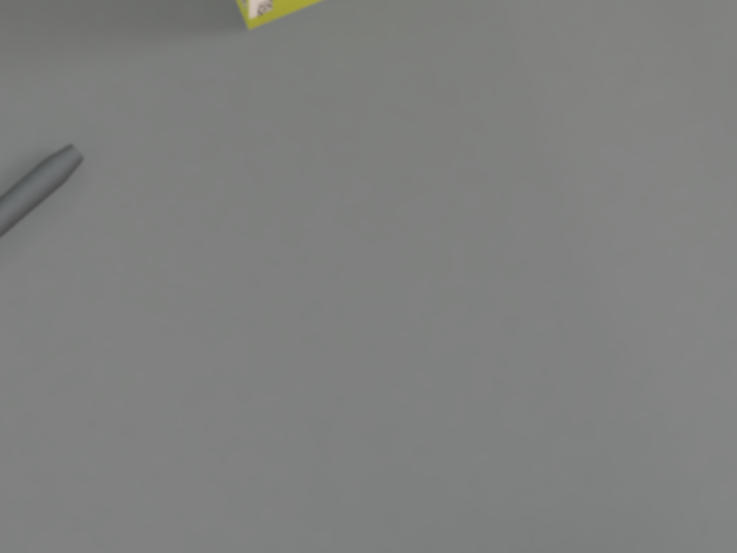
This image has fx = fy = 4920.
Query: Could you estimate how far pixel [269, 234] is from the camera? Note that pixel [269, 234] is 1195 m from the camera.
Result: 1195 m can't be right. It looks like about 1195mm.
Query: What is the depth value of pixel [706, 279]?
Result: That's 1196mm.
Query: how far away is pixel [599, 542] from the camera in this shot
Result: Maybe 1183mm.
